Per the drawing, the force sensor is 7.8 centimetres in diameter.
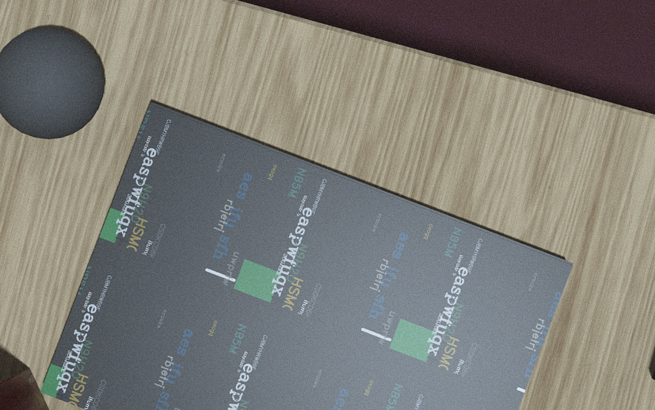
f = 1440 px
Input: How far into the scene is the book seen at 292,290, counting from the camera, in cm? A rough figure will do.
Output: roughly 56 centimetres
